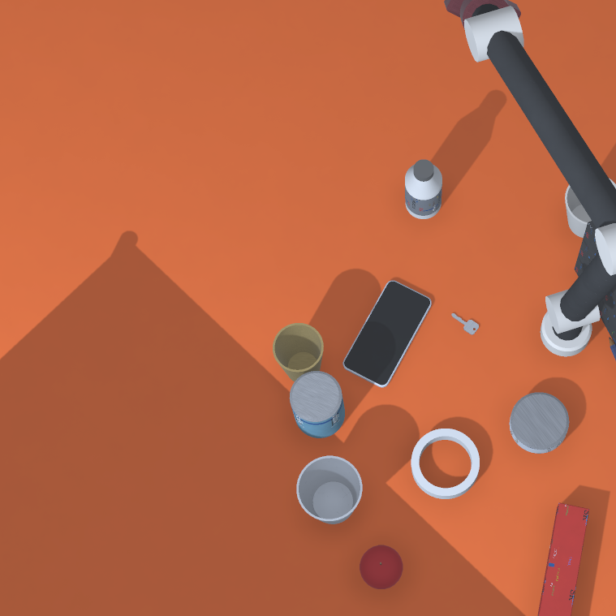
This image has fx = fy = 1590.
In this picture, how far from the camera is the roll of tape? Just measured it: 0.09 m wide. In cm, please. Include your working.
True size ≈ 9.0 cm (your figure)
Endpoints: (411, 463), (479, 463)
Size in the image = 479 − 411 = 68 px
Distance from the camera = focal length × true size ÷ size in the image = 1590 × 9.0 ÷ 68 = 210.4 cm
